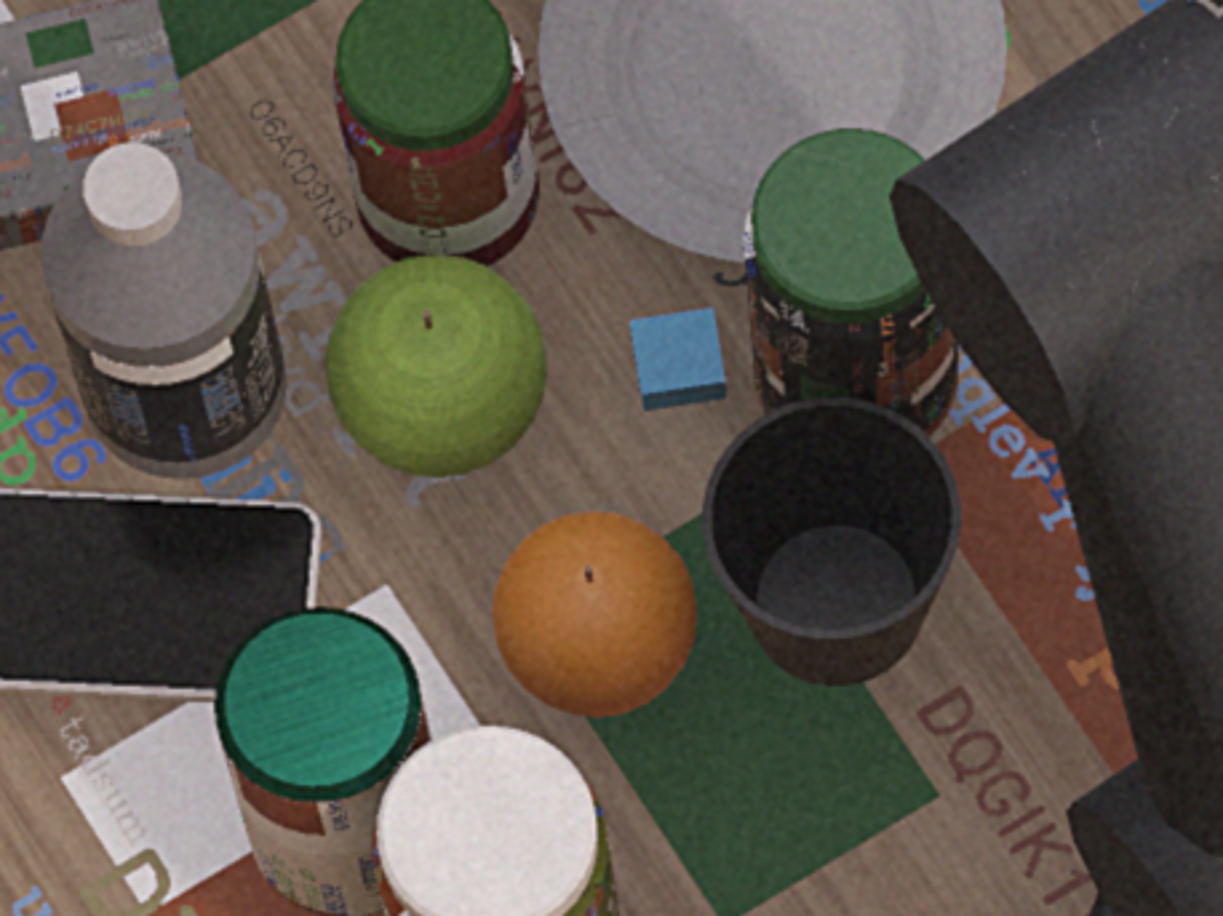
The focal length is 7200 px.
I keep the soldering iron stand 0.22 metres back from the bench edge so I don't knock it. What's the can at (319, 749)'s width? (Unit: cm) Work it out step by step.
Distance ≈ 227.3 cm
Edges: (233, 786), (430, 737)
Apparent size = √((430 − 233)² + (786 − 737)²) = 203 px
Real size = distance × apparent size / focal length = 227.3 × 203 / 7200 = 6.4 cm
